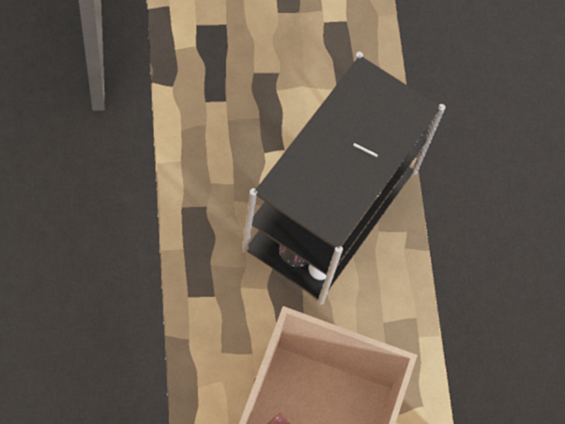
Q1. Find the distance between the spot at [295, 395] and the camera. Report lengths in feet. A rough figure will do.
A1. 8 feet

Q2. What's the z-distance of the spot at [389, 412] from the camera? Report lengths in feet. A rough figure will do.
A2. 8 feet

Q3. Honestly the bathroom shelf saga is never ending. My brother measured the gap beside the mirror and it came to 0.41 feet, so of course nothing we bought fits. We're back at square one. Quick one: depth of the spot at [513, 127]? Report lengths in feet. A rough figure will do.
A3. 12 feet

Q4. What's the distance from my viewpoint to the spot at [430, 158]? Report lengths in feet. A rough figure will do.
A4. 11 feet

